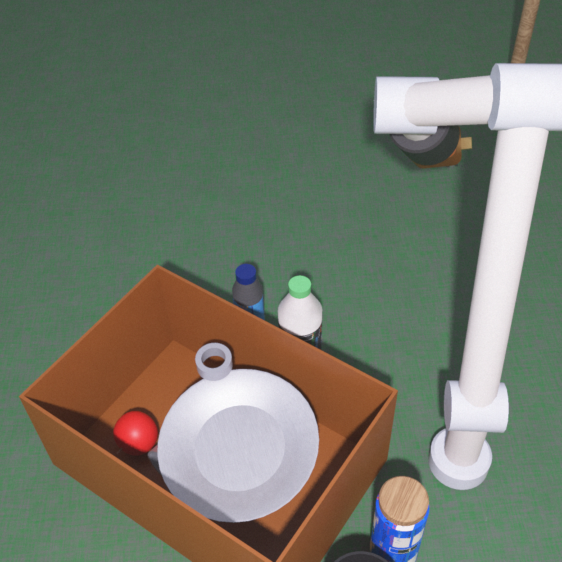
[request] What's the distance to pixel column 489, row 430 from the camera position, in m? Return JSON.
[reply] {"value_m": 0.93}
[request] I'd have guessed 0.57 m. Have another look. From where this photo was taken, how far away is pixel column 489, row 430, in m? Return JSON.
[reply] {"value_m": 0.93}
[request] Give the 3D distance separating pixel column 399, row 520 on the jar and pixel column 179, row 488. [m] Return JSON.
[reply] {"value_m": 0.27}
